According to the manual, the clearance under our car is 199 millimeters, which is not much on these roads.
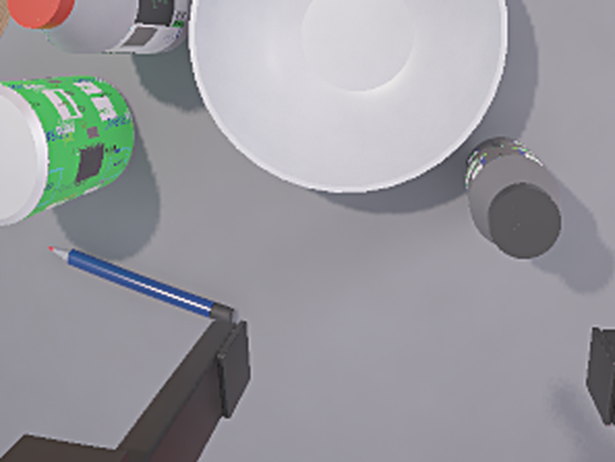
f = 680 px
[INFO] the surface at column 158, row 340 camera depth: 459 millimeters
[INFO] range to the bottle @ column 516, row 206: 265 millimeters
